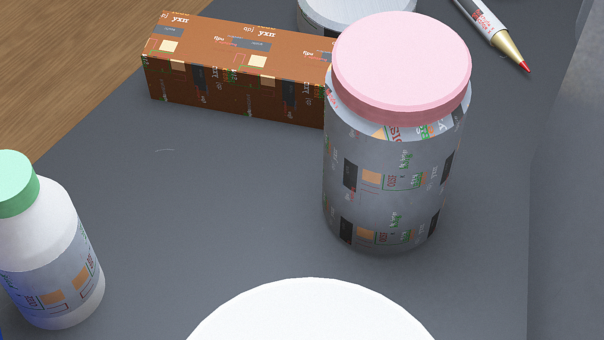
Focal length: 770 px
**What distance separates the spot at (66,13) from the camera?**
Around 1561 millimeters

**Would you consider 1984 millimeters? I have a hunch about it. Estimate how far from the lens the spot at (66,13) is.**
Around 1561 millimeters

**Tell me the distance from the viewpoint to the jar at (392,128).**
Around 359 millimeters

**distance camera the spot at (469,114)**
Around 513 millimeters

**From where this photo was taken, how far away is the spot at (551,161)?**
Around 425 millimeters

